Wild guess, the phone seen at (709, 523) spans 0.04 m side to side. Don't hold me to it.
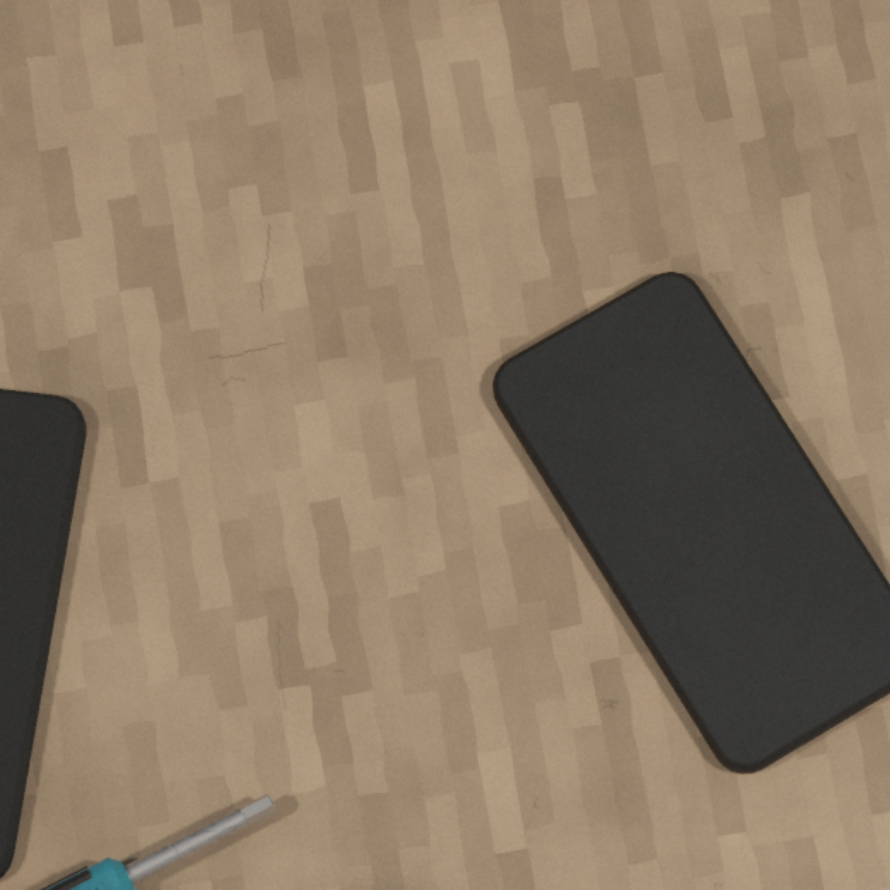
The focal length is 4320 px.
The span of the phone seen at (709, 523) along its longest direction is 0.16 m.
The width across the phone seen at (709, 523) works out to 0.08 m.
